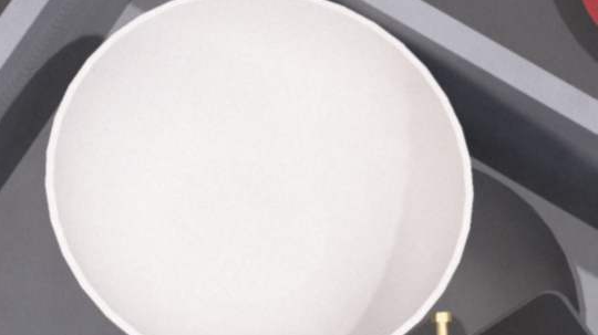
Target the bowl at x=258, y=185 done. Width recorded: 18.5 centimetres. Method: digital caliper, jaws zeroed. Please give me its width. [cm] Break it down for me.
Actual span = 18.5 cm, as given
Answer: 18.5 cm
